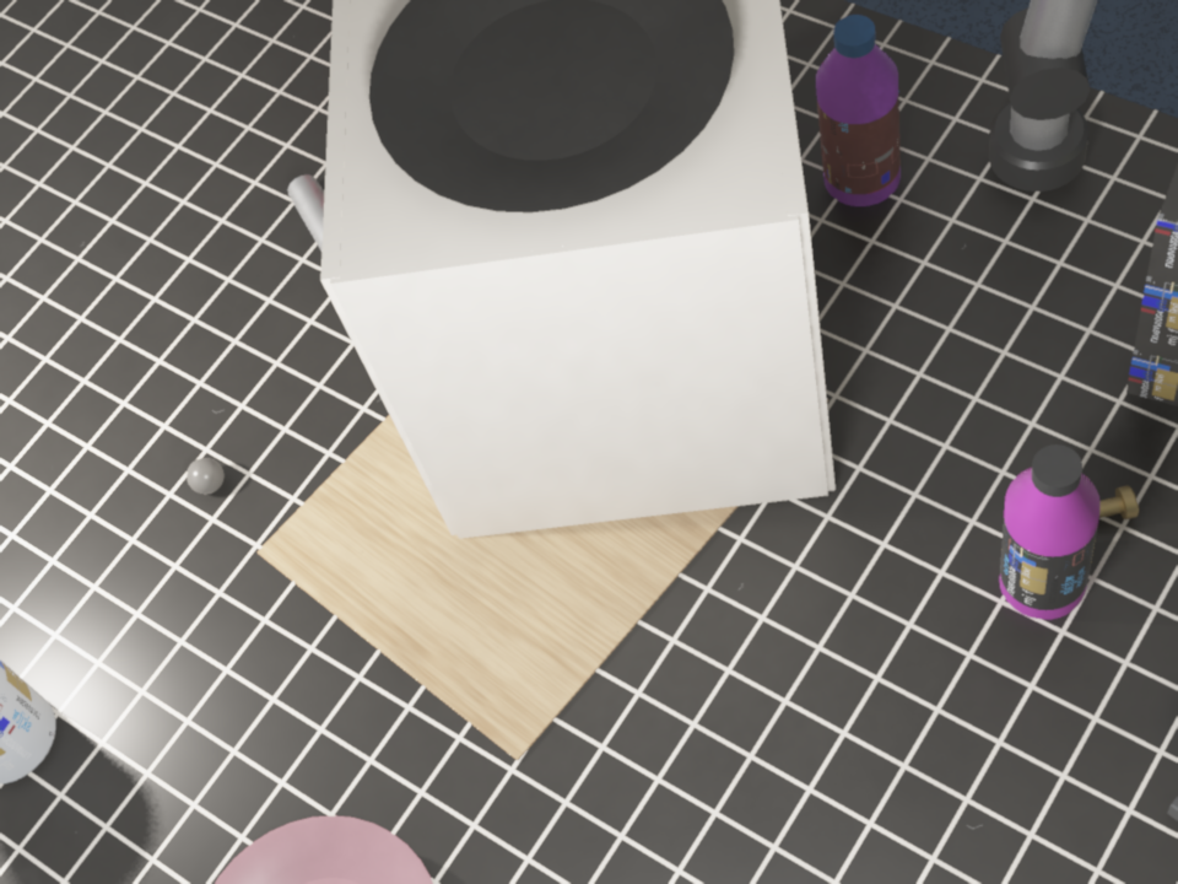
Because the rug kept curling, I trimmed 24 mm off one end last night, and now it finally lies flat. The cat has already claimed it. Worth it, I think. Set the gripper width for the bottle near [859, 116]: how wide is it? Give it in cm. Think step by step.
Depth ~ 132.5 cm
Edge pixels: (818, 112), (898, 108)
Size in pixels = sqrt((898 - 818)**2 + (112 - 108)**2) = 80 px
Focal length ~ 1760 px
Physical size = depth * size in pixels / focal length = 132.5 * 80 / 1760 = 6.0 cm
